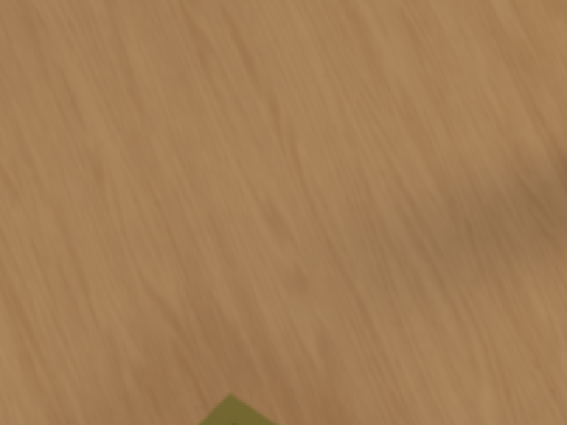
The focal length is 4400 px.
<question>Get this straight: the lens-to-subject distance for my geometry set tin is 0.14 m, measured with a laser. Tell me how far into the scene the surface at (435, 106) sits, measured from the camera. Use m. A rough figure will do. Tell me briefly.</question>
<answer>Looks like 2.4 m.</answer>
